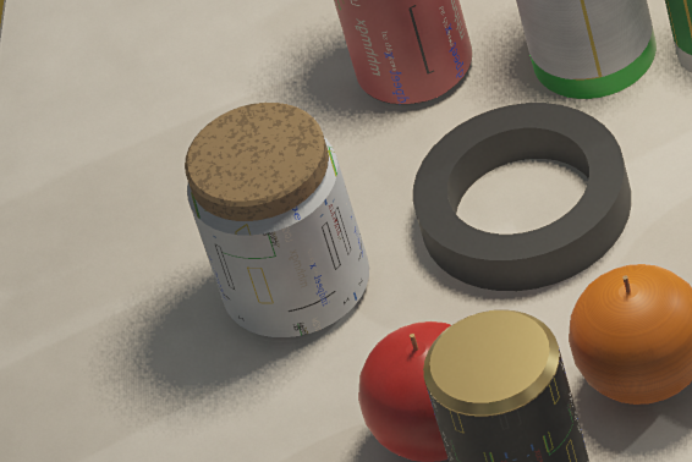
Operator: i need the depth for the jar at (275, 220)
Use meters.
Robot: 2.25 metres
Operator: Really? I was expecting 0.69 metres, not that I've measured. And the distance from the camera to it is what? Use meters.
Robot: 2.25 metres
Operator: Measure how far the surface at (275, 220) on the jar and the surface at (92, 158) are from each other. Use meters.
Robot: 0.22 metres
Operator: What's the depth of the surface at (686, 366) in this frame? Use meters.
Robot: 2.2 metres
